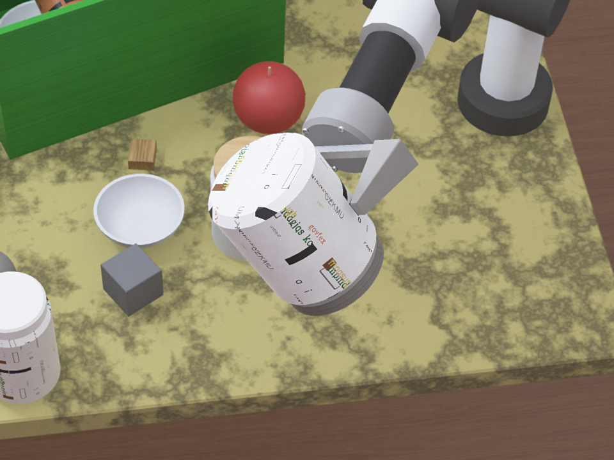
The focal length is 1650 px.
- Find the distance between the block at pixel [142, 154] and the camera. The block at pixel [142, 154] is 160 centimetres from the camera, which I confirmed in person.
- According to the information above, 160 centimetres.
